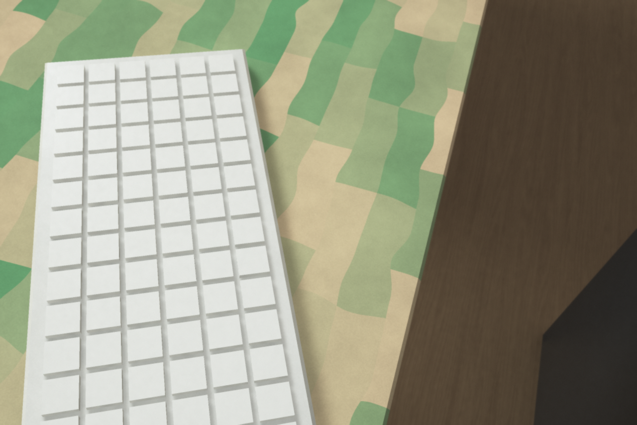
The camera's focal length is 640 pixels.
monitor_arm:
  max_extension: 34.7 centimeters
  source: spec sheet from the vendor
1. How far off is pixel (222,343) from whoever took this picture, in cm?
30.8 centimeters
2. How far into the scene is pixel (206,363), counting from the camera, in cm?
30.5 centimeters
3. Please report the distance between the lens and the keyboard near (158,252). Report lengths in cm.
33.8 centimeters
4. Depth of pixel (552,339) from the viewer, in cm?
107.7 centimeters
